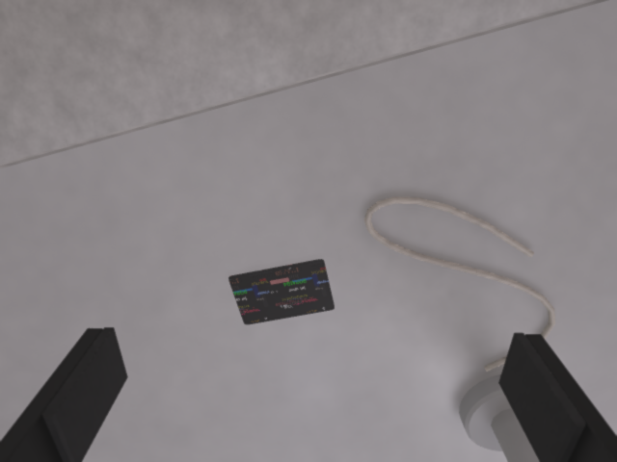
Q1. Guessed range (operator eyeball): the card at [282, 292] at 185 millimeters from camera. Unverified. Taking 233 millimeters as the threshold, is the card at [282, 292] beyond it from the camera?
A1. Yep.

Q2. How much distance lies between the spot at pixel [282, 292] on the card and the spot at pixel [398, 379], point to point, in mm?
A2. About 154 millimeters.

